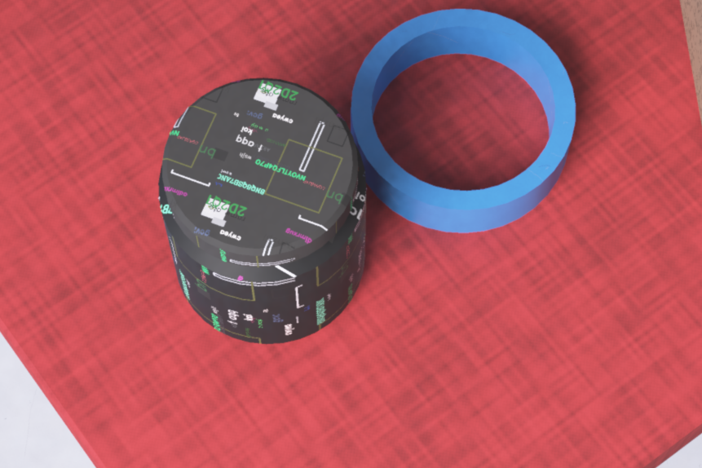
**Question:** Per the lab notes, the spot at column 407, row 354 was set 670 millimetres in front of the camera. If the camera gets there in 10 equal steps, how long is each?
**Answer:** 67 millimetres

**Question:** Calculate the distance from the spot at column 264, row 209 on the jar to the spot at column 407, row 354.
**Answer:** about 101 millimetres

